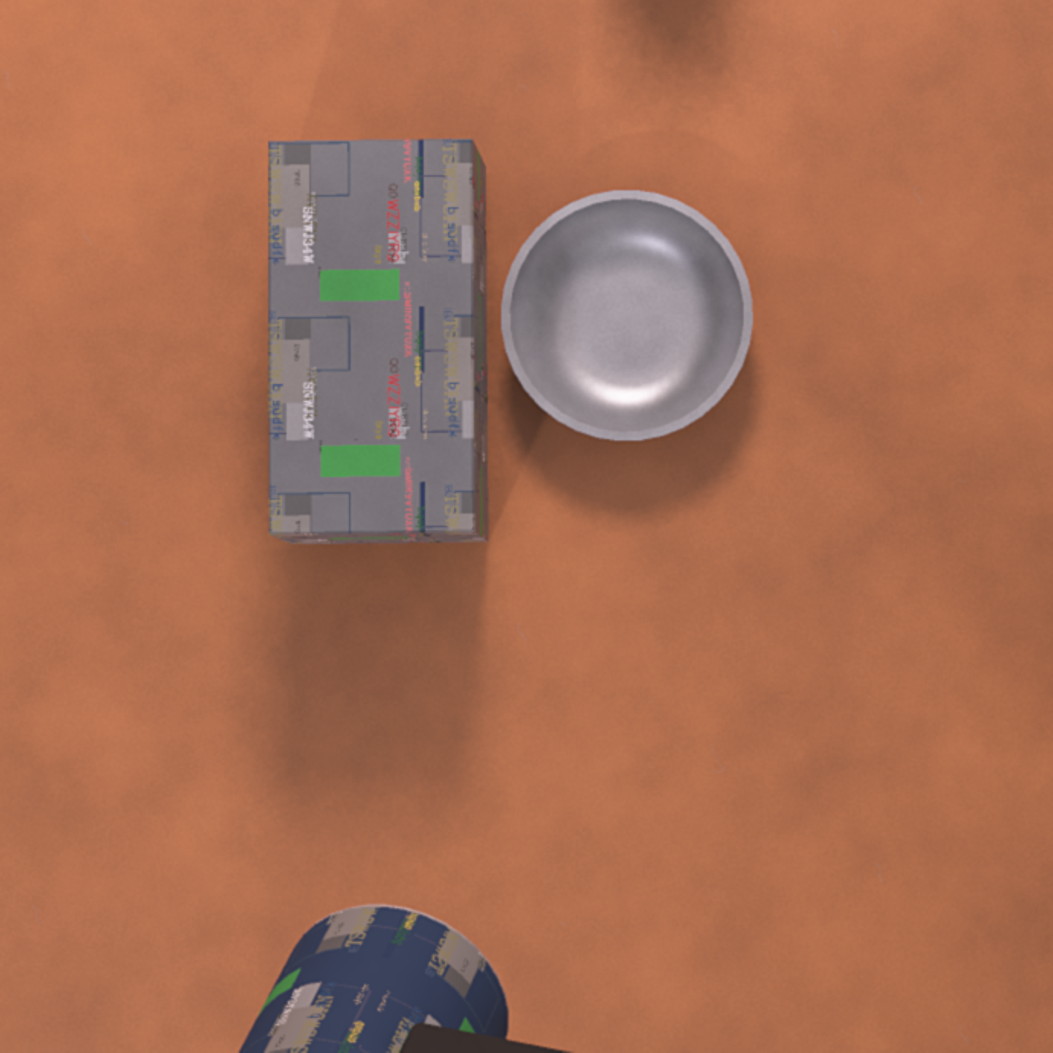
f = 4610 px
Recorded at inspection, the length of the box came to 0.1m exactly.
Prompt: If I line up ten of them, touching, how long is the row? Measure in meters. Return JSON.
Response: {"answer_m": 1}

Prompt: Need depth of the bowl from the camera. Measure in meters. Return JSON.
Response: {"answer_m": 1.2}

